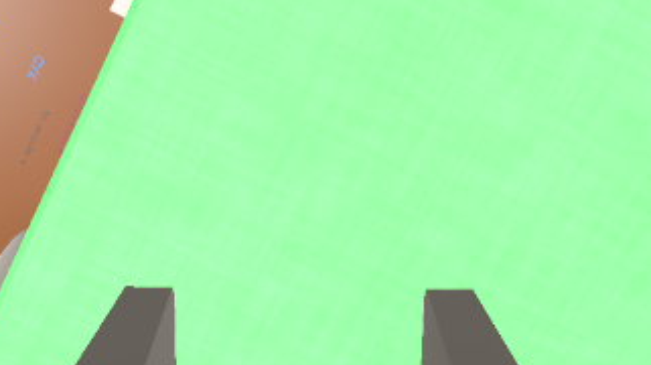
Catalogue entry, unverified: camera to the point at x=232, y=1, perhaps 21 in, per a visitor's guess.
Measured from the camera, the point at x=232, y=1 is 9.8 in away.
